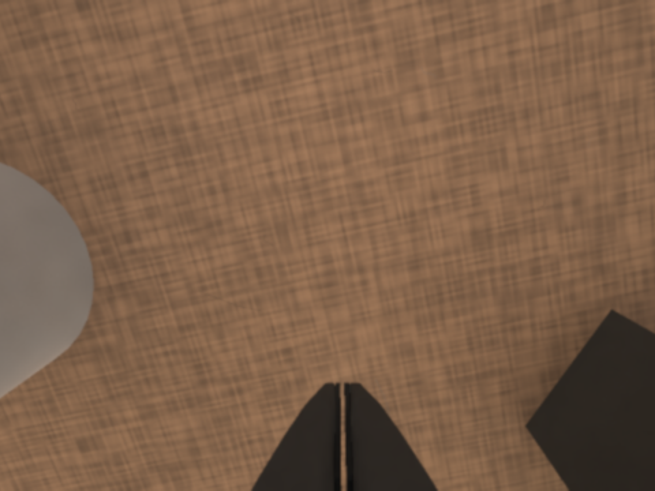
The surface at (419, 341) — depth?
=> 12.3 centimetres
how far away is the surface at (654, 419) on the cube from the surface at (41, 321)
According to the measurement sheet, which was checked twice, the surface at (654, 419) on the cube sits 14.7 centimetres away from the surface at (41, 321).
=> 14.7 centimetres
